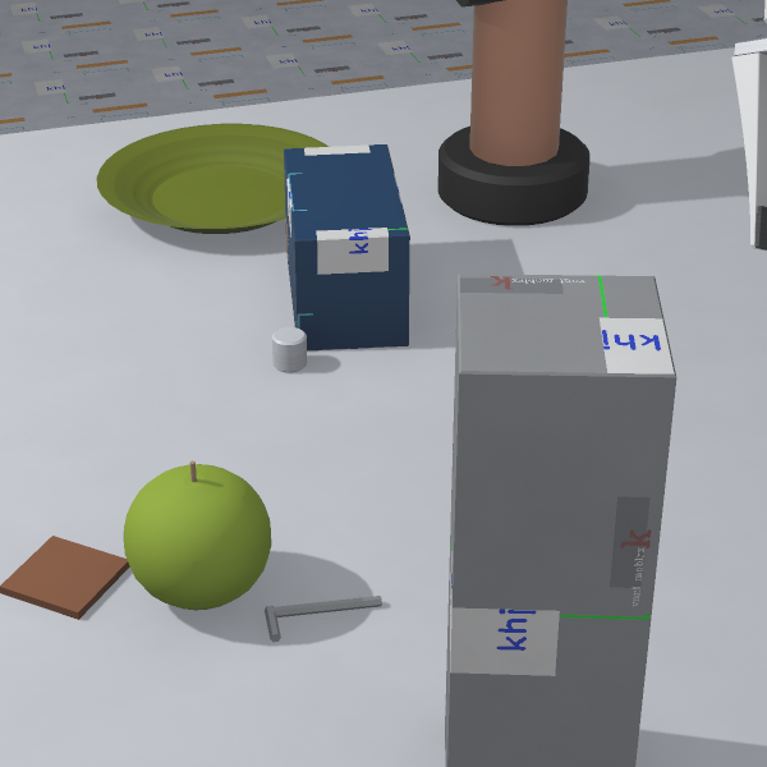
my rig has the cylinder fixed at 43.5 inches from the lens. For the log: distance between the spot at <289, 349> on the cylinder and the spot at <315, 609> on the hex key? 9.5 inches
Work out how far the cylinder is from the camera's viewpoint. 43.5 inches
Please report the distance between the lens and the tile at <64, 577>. 36.8 inches
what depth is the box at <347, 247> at 43.2 inches
